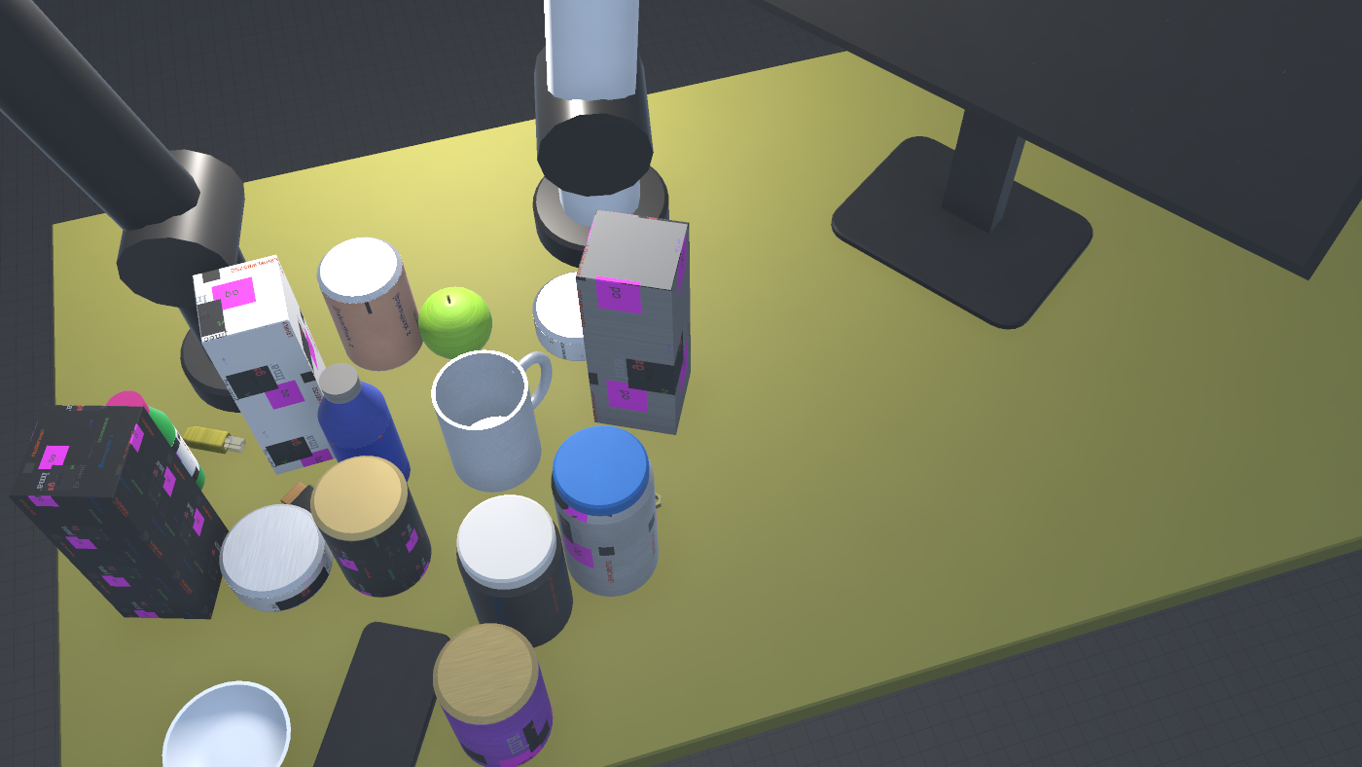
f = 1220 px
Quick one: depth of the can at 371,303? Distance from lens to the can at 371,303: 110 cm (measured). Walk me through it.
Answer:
Distance from the camera = 110.0 cm, as given
Answer: 110.0 cm
